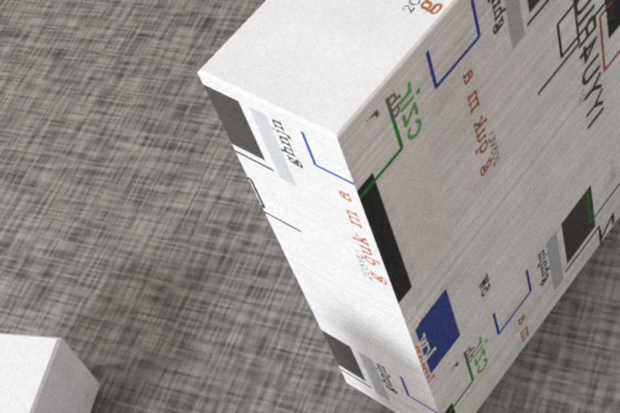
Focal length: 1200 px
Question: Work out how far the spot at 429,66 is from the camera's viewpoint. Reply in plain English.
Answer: 375 mm or so.

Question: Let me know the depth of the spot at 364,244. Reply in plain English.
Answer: I'd say 401 mm.

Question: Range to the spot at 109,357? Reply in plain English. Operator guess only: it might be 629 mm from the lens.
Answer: It's roughly 589 mm from the lens.

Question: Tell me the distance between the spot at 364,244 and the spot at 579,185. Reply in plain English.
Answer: About 146 mm.

